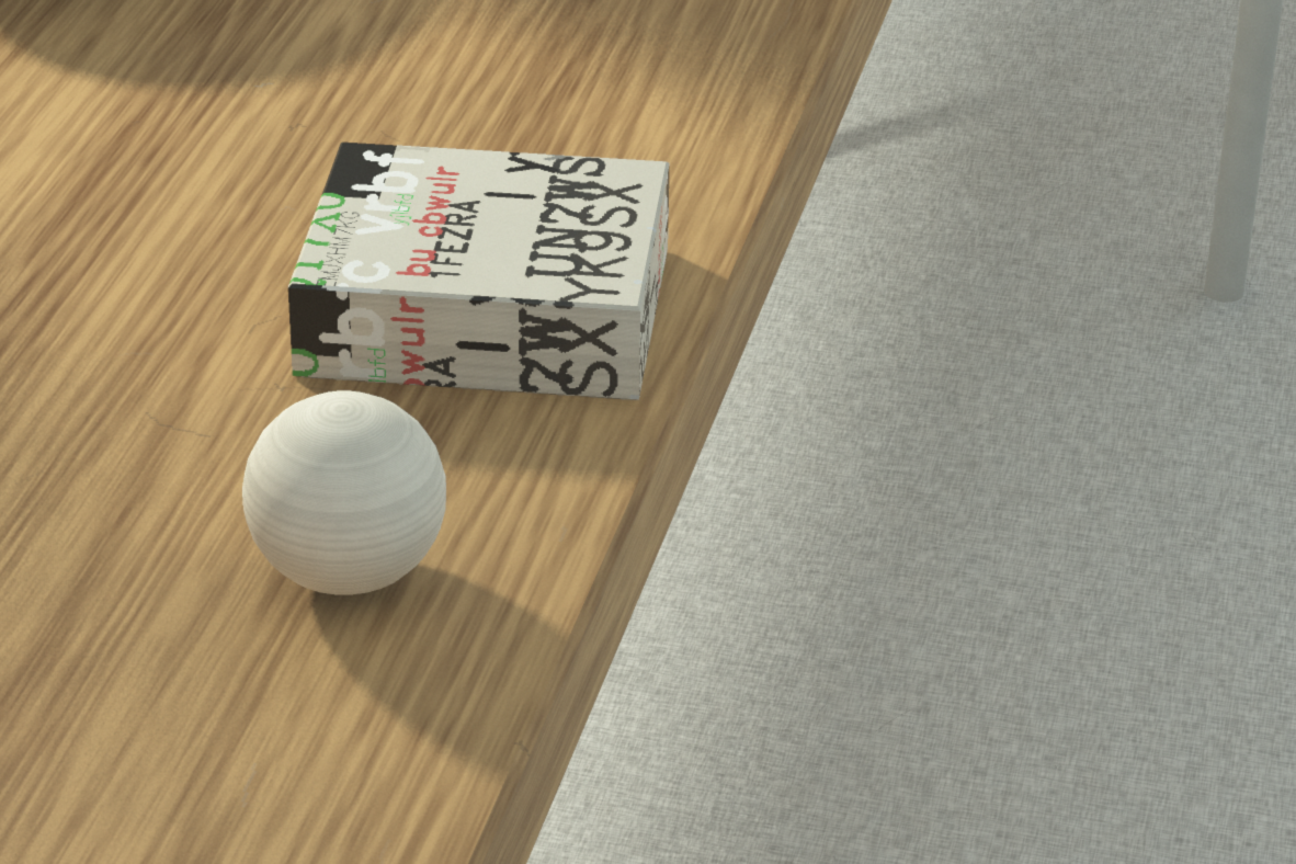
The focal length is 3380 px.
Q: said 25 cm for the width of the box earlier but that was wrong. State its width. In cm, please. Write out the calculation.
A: Distance from the camera ≈ 78.3 cm
Opposite edges: (299, 257), (660, 281)
Size in pixels = √((660 − 299)² + (281 − 257)²) = 362 px
Actual size = distance from the camera × size in pixels / focal length = 78.3 × 362 / 3380 = 8.4 cm
